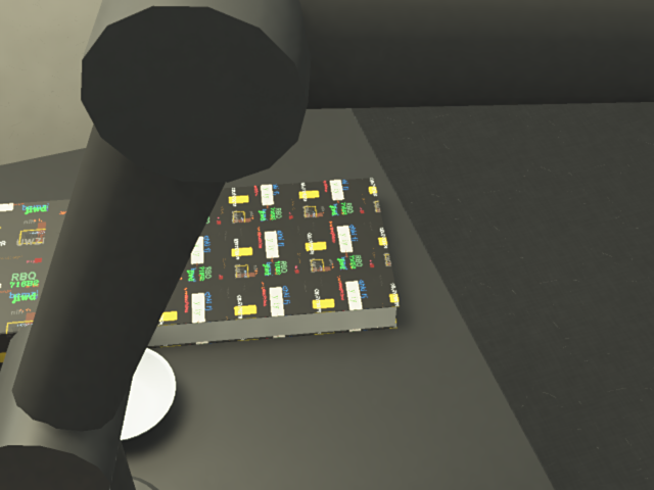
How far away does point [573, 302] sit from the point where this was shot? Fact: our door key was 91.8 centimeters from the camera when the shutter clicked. 175 centimeters
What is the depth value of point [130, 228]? 35.3 centimeters
